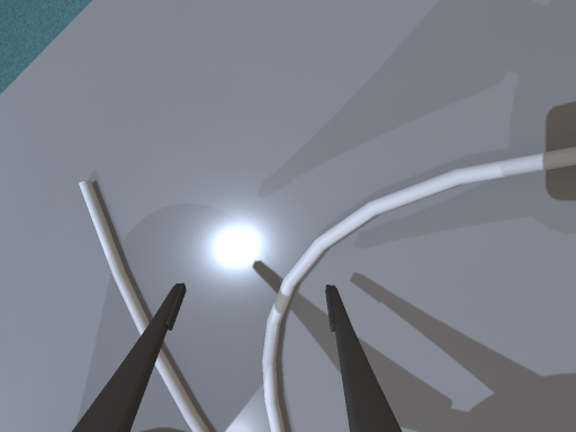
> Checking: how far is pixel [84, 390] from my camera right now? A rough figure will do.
0.17 metres from the camera.
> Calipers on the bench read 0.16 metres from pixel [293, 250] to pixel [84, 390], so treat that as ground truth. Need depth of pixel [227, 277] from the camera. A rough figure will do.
The camera is 0.15 metres from pixel [227, 277].
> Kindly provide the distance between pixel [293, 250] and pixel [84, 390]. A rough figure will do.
0.16 metres, as you mentioned.
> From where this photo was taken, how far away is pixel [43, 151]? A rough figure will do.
It's 0.19 metres away.
